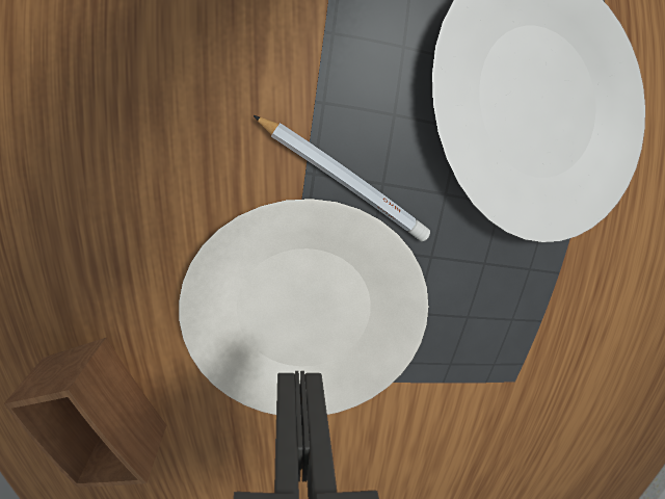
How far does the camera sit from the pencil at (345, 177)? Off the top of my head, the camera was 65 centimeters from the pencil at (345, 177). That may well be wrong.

21.9 centimeters

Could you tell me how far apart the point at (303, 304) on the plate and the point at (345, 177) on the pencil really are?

8.8 centimeters

